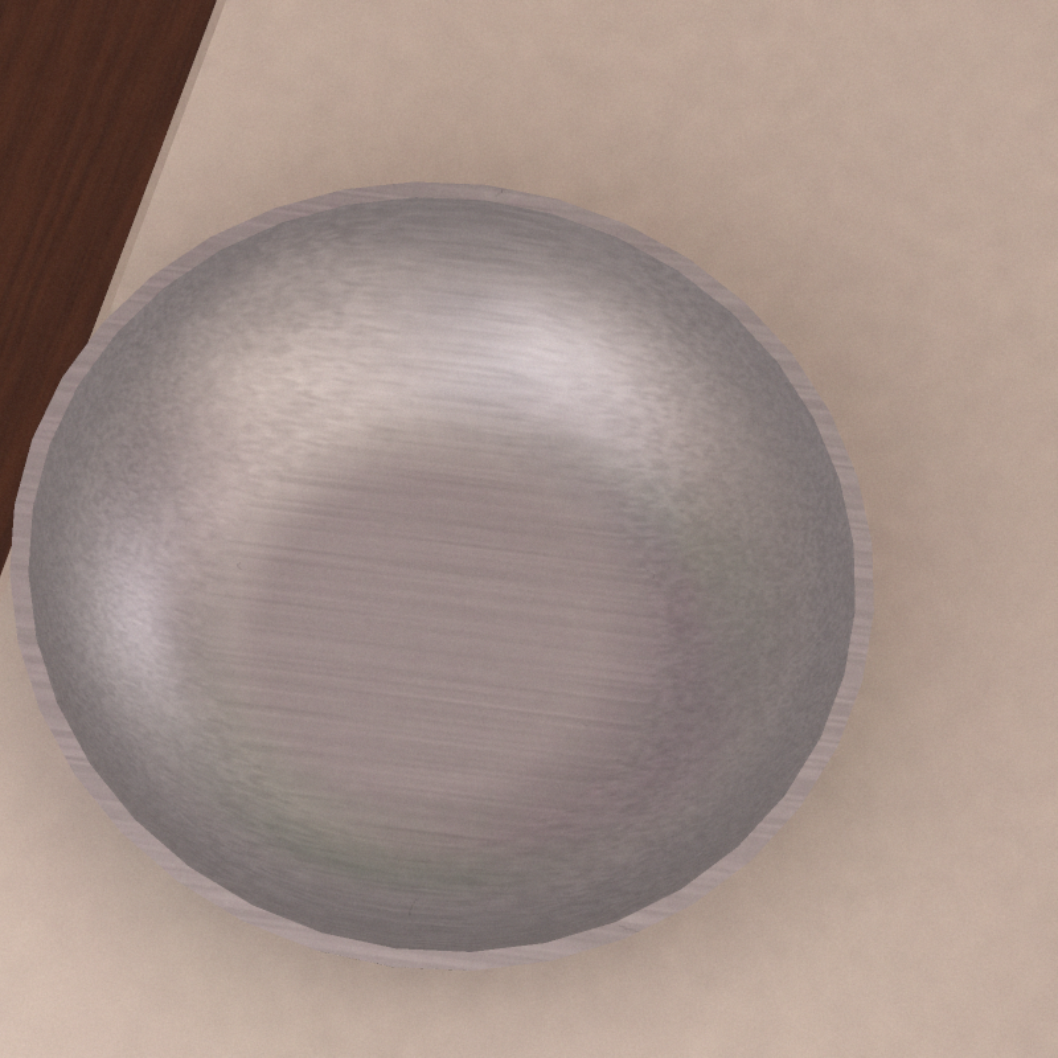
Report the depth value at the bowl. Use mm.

675

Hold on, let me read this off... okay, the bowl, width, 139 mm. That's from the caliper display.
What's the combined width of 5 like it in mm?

695

